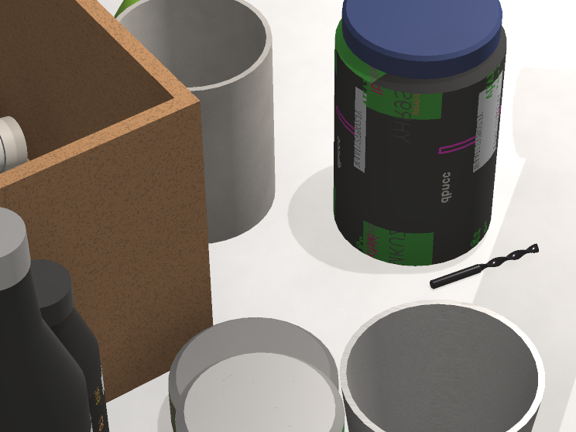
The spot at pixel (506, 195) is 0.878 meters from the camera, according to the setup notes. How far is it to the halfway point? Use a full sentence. It works out to 0.439 meters.
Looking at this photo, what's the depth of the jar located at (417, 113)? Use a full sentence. In camera coordinates, the jar located at (417, 113) has a depth of 0.775 meters.
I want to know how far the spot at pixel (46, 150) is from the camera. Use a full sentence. The spot at pixel (46, 150) has a depth from the camera of 0.869 meters.
